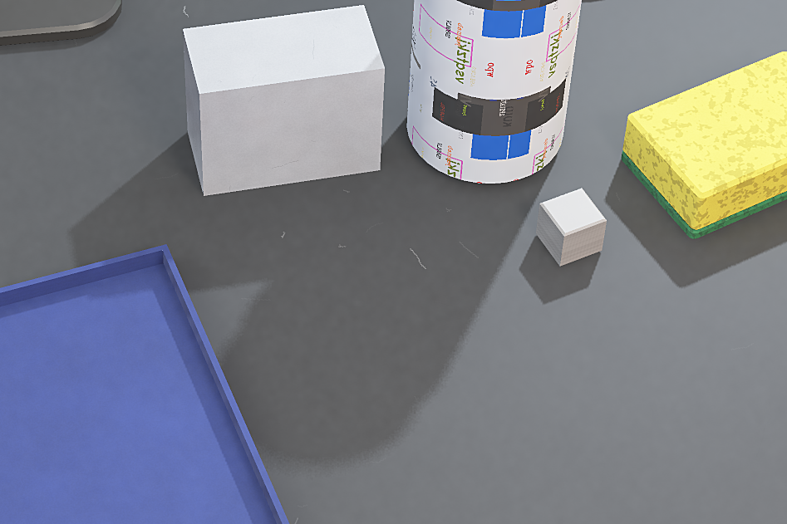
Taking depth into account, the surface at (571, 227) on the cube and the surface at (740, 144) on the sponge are 0.1 m apart.
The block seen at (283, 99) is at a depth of 1.097 m.
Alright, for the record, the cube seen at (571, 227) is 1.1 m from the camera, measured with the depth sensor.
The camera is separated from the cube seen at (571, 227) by 1.1 m.
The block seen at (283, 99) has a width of 0.098 m.
